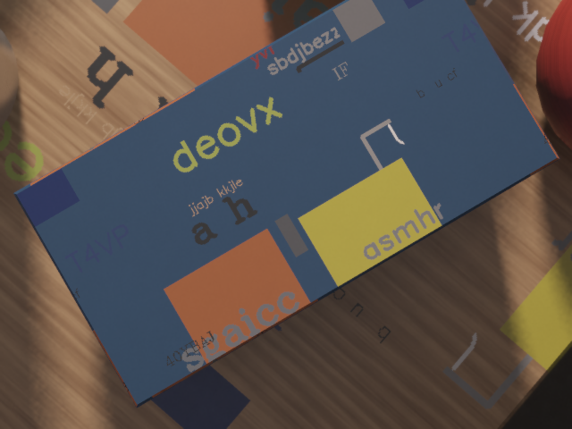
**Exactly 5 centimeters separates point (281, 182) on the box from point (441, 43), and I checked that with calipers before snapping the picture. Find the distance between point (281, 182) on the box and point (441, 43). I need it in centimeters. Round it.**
5 centimeters.

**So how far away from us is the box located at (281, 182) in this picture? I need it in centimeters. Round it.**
17 centimeters.

